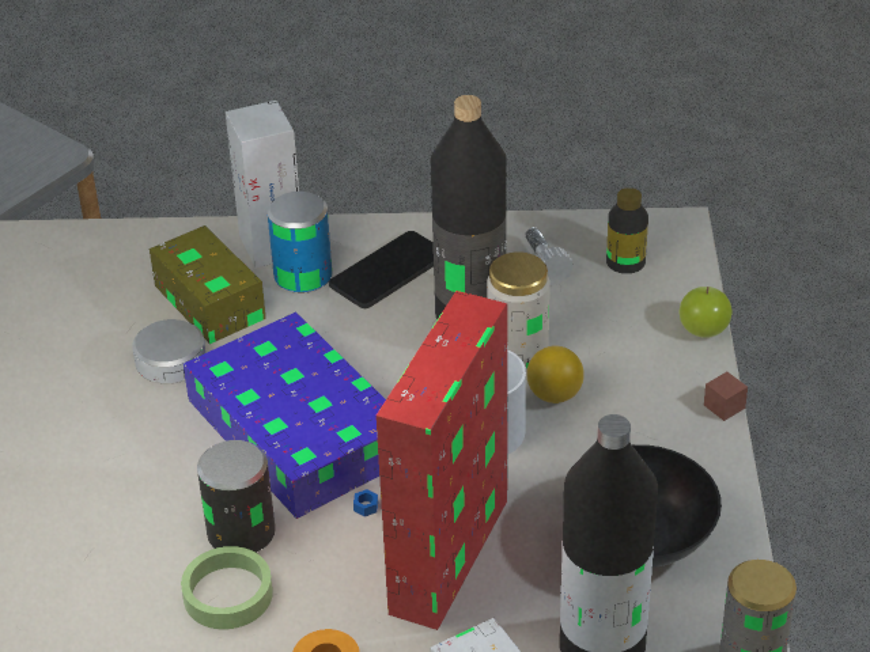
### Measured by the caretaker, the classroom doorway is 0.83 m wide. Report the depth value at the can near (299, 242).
I'd estimate 2.29 m.

